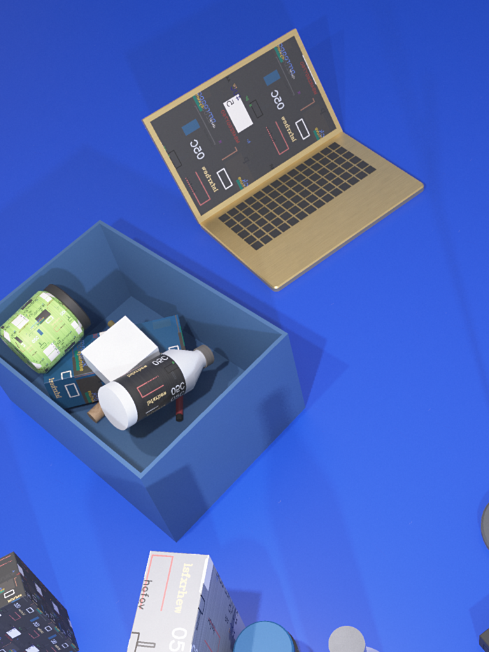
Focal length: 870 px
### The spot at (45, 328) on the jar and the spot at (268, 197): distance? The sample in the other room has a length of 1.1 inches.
19.7 inches.

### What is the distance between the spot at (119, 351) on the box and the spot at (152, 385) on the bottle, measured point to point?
3.2 inches.

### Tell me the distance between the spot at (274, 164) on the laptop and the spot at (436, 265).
14.2 inches.

